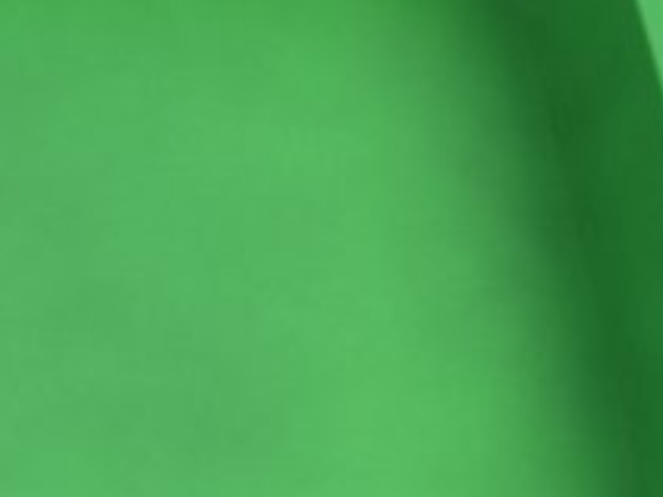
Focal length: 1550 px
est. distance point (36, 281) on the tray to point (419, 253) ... 6 cm
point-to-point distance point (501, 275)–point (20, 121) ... 7 cm
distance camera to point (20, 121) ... 22 cm
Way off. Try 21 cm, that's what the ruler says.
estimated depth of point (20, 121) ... 21 cm
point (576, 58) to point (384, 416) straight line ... 6 cm
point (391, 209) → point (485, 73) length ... 3 cm
